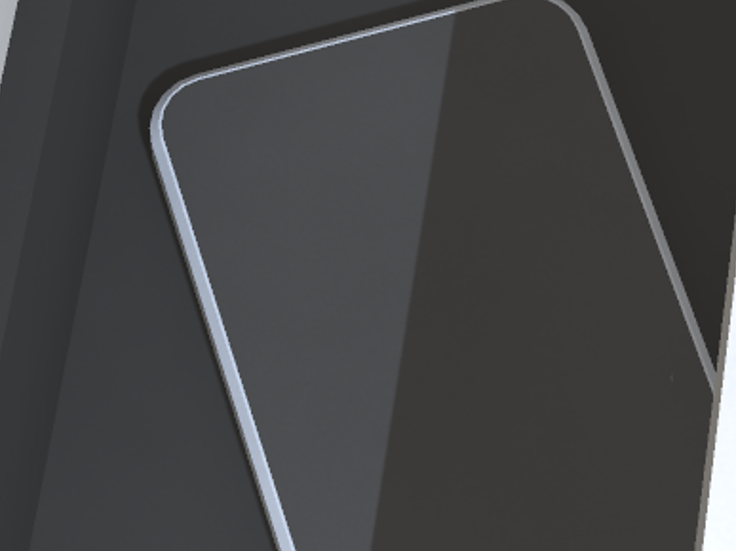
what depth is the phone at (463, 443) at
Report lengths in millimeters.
629 mm.
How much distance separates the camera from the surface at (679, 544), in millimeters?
623 mm.
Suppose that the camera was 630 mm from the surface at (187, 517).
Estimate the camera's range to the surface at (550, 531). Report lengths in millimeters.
622 mm.
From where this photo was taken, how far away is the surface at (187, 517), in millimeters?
630 mm.
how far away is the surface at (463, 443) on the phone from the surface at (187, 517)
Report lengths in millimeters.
46 mm.
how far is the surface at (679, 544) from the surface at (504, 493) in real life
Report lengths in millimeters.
29 mm.
